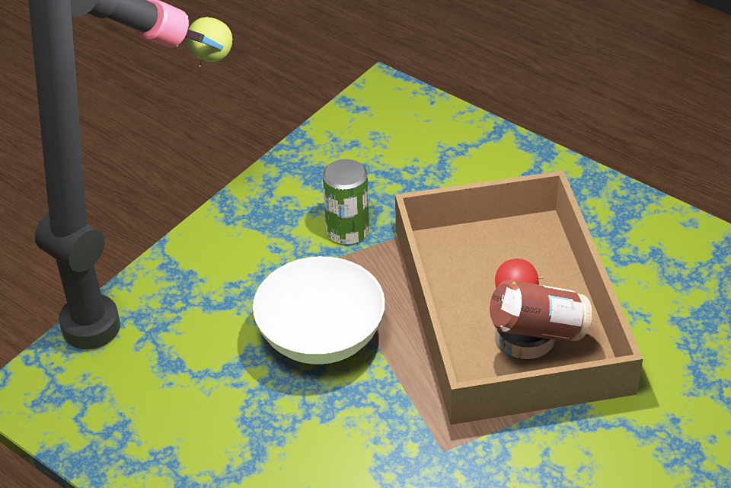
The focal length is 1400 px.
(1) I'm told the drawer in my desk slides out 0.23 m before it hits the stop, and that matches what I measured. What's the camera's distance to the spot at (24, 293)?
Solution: It's about 3.08 m away.
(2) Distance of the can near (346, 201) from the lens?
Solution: Roughly 2.06 m from the viewpoint.
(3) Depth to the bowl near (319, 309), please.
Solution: The bowl near (319, 309) sits about 2.03 m away.
